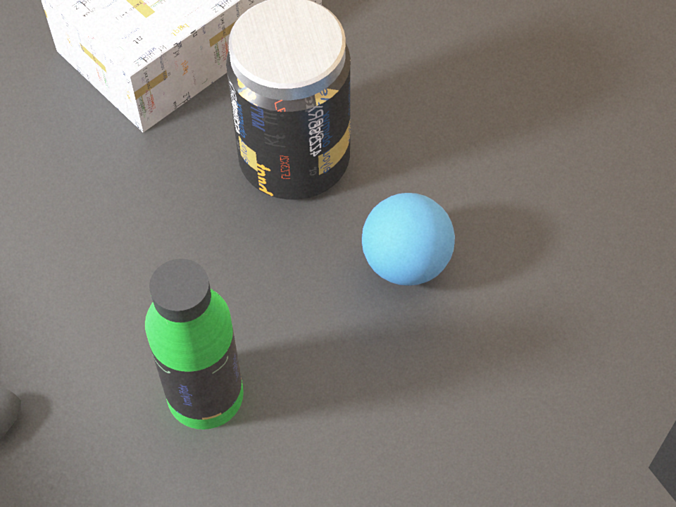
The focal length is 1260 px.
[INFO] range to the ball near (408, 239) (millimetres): 746
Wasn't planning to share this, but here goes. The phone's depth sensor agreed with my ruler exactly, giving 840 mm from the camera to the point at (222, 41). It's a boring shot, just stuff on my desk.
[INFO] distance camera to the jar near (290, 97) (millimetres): 723
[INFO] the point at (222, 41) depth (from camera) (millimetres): 840
